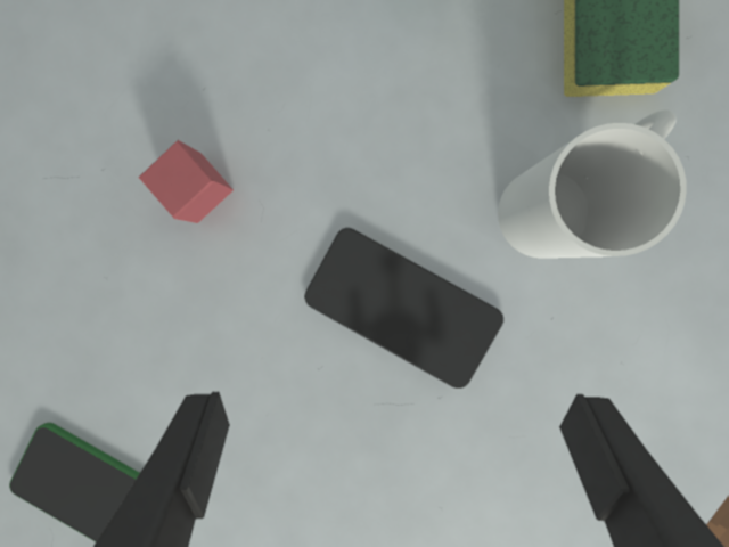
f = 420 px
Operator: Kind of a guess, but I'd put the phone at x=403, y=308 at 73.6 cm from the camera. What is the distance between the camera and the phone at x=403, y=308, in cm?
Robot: 33.3
